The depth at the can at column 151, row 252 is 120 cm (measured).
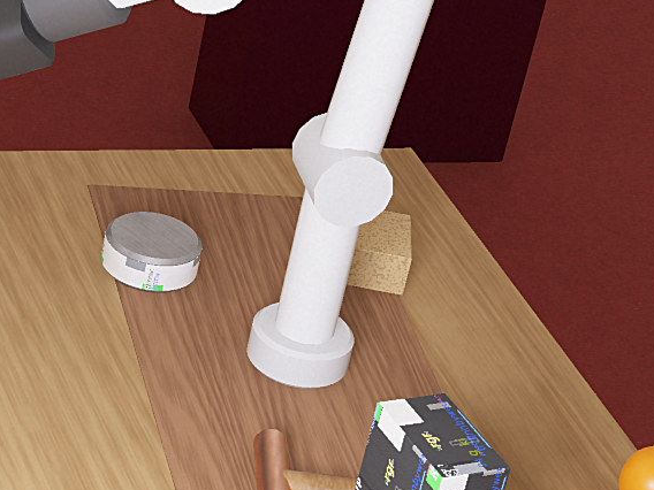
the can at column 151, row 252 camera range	120 cm
